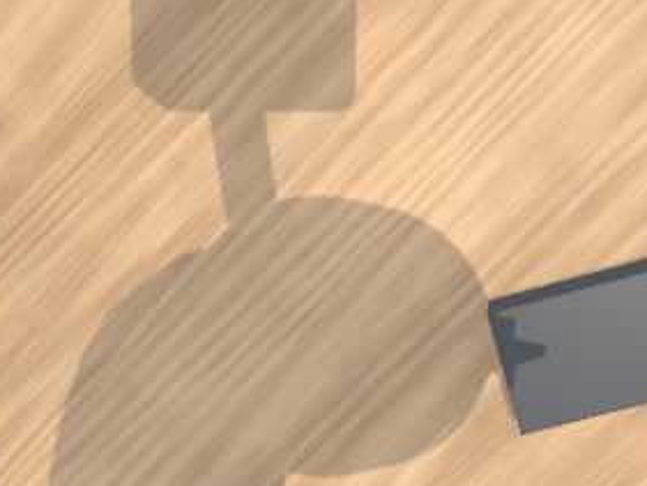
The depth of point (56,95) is 43.7cm.
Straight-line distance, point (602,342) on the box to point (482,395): 6.6cm.
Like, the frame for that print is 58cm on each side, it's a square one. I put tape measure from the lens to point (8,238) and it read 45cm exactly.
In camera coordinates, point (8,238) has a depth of 45cm.
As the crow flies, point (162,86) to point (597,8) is 18.8cm.
